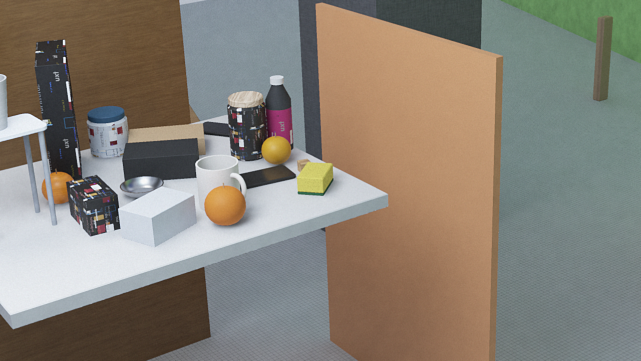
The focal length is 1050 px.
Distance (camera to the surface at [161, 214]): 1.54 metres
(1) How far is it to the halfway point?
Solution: 0.77 metres
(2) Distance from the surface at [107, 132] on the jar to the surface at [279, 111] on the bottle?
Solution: about 0.31 metres
